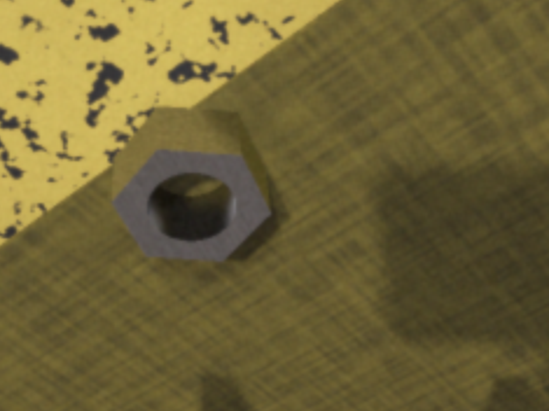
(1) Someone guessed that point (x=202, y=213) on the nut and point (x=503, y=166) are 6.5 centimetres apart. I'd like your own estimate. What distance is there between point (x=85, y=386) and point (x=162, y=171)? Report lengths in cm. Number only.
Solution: 7.9
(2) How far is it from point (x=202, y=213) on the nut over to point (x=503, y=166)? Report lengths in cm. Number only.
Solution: 6
